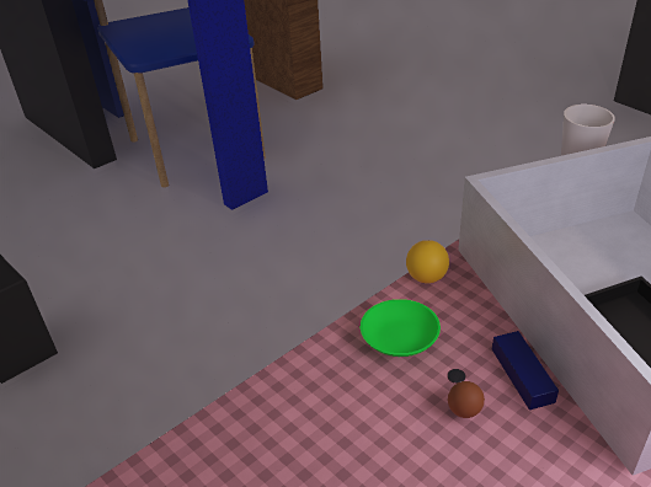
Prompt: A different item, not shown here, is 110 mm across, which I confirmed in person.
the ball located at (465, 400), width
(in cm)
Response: ~3.8 cm

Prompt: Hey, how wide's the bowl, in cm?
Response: ~9.5 cm

